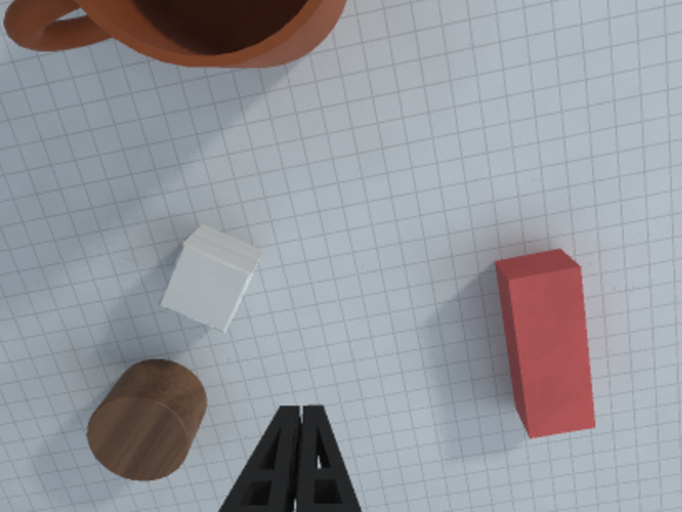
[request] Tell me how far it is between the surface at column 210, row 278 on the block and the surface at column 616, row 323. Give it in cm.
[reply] Around 19.4cm.
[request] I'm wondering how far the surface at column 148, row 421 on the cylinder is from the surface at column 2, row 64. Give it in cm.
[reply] Roughly 16.8cm.
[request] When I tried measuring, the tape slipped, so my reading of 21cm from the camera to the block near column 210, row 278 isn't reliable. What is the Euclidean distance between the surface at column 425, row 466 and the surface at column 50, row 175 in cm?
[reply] I get 23.6cm.
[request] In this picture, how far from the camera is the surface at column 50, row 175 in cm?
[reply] Around 24.2cm.
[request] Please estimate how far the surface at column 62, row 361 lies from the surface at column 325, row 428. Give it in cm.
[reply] Somewhere around 19.8cm.
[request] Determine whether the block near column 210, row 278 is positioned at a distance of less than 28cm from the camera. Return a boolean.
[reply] True
